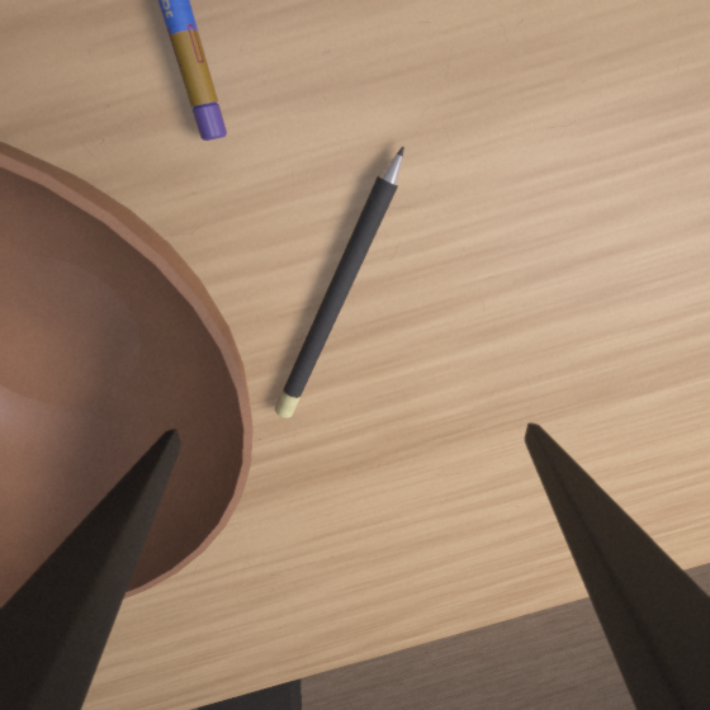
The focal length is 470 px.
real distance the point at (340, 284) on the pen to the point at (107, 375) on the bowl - 0.117 metres
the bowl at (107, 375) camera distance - 0.218 metres
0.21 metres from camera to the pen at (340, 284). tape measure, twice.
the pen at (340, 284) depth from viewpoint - 0.21 metres
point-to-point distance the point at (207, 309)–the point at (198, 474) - 0.1 metres
